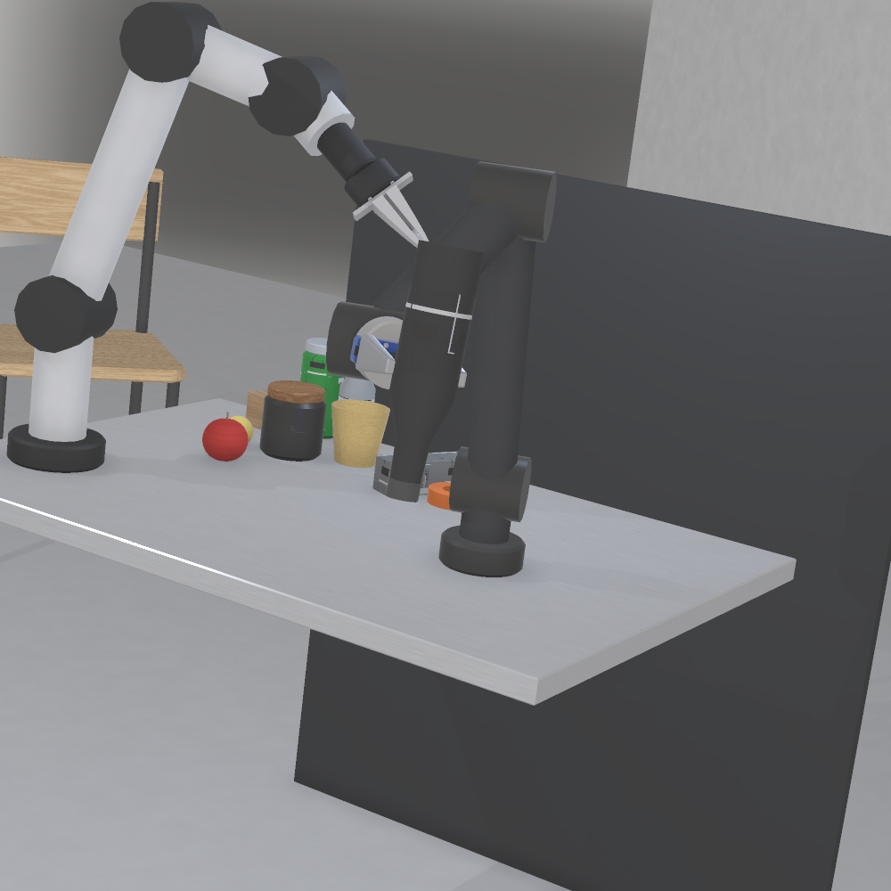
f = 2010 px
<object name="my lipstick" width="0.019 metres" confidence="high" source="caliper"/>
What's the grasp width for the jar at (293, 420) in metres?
0.08 metres
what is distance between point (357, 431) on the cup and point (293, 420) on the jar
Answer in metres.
0.09 metres
